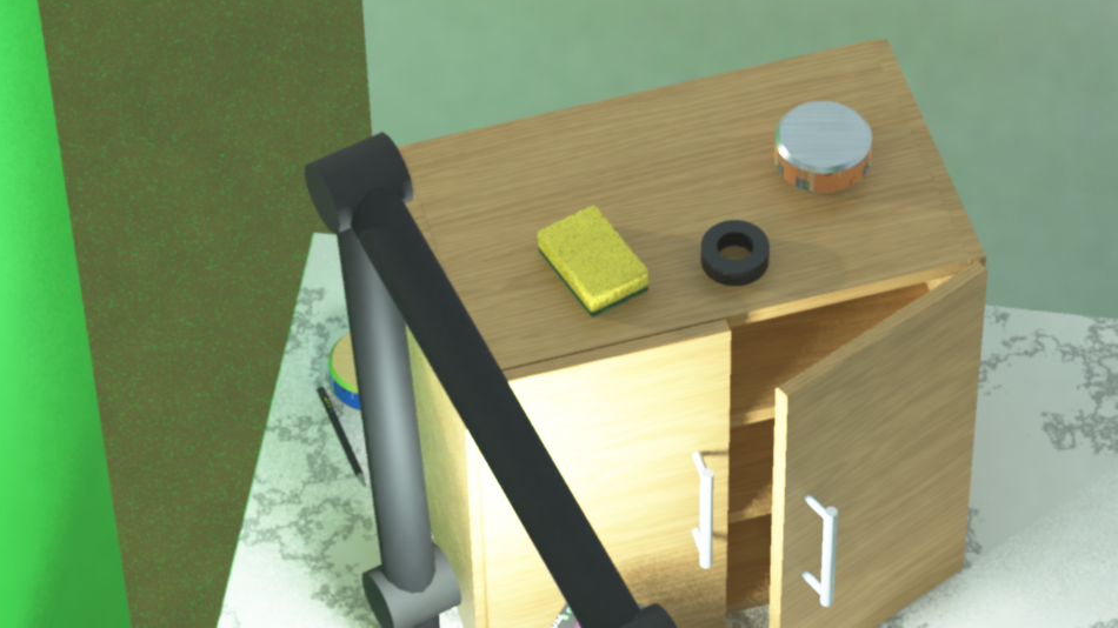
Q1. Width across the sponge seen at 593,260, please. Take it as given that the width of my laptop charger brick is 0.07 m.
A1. 0.06 m

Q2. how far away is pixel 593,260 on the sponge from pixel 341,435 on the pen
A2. 0.55 m

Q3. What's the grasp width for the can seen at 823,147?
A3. 0.08 m

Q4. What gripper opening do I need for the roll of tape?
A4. 0.06 m

